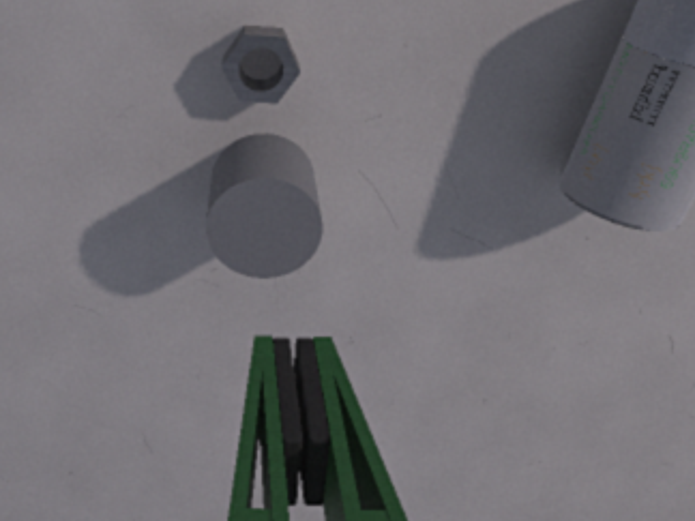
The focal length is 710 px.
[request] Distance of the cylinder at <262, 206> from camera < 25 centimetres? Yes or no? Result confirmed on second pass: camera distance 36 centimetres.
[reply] No.
